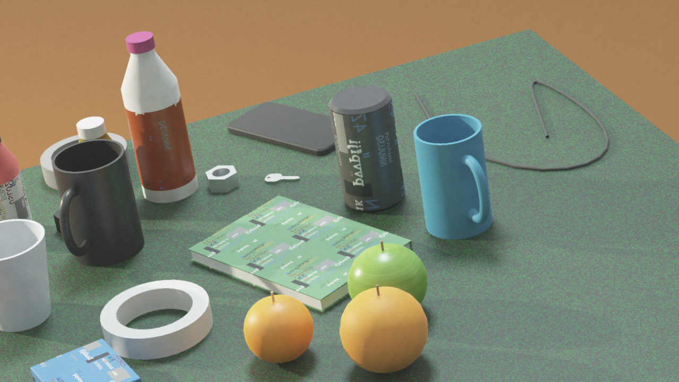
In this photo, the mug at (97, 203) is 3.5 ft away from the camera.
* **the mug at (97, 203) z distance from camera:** 3.5 ft
